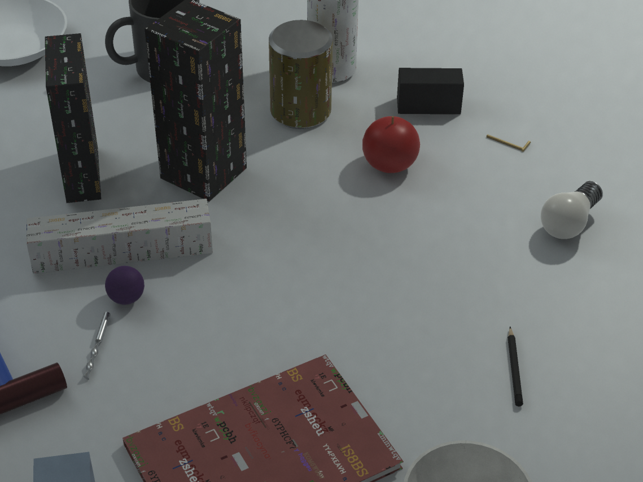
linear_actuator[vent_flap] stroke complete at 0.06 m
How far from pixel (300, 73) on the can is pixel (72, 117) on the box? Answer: 0.273 m
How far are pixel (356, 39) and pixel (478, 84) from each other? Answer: 0.163 m
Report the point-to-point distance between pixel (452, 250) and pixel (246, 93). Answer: 0.36 m
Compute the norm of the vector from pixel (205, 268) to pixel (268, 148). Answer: 0.208 m
